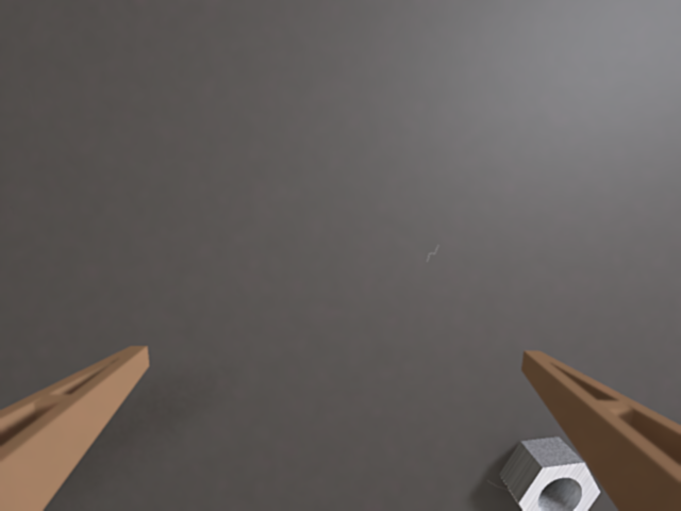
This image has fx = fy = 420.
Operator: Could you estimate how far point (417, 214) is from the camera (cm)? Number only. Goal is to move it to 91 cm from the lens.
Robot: 18.9
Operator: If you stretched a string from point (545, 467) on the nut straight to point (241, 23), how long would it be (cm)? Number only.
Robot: 24.4
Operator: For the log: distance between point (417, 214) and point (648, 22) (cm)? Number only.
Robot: 13.1
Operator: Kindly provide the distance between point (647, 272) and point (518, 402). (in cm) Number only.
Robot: 9.3
